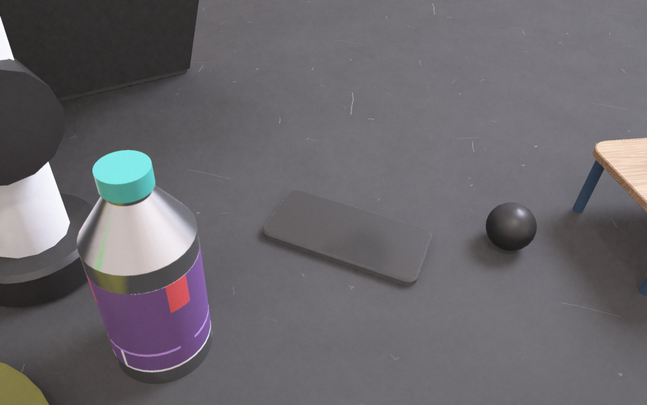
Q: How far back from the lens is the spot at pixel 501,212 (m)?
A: ~0.457 m
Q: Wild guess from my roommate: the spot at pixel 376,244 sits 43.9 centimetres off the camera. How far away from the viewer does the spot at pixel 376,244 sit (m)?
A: ~0.461 m
